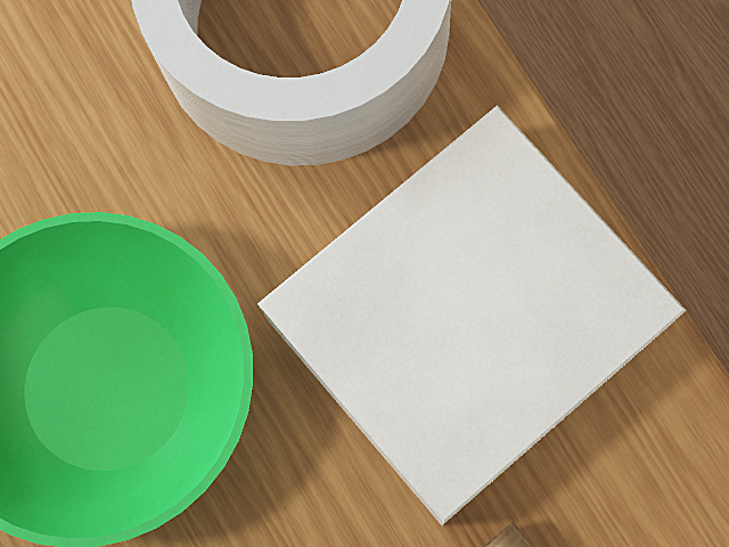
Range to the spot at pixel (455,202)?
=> Approx. 42.3 cm
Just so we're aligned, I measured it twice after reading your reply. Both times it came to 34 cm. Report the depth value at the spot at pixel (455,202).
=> 34 cm
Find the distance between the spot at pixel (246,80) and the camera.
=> Approx. 33.7 cm
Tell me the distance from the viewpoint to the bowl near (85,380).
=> Approx. 35.8 cm
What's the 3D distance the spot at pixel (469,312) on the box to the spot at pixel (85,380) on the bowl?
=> Approx. 10.6 cm
